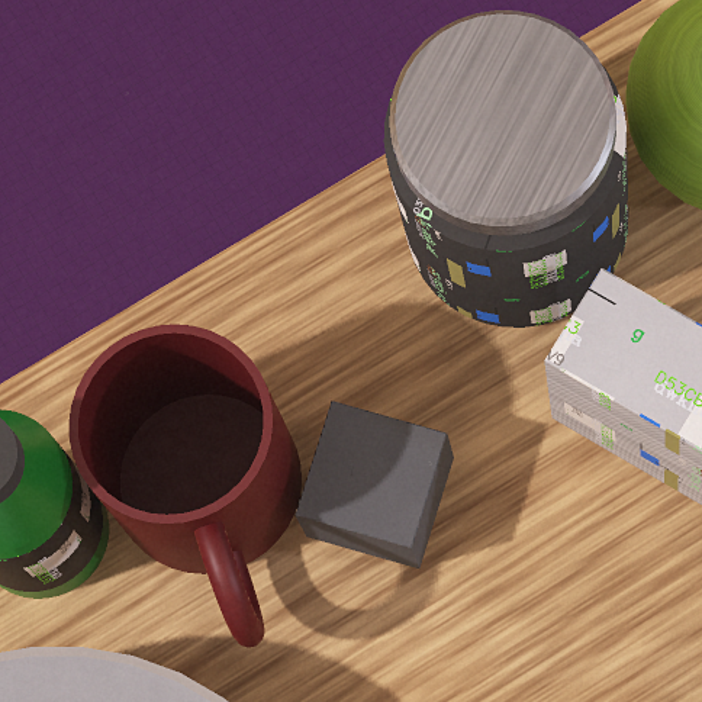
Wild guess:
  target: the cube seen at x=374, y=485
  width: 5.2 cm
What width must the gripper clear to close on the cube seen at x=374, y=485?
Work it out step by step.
Distance from the camera ≈ 114.9 cm
Edge pixels: (310, 466), (439, 502)
Apparent size = √((439 - 310)² + (502 - 466)²) = 134 px
Focal length ≈ 3390 px
Physical size = distance from the camera · apparent size / focal length = 114.9 · 134 / 3390 = 4.5 cm
